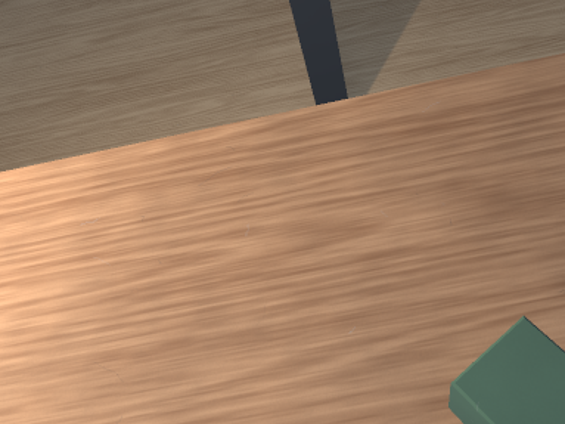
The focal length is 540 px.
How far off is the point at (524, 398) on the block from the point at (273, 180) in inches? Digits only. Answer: 7.1
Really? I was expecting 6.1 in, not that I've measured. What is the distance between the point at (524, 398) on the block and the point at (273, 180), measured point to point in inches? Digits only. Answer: 7.1
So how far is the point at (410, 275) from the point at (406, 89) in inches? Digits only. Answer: 5
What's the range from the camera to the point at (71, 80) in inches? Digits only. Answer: 75
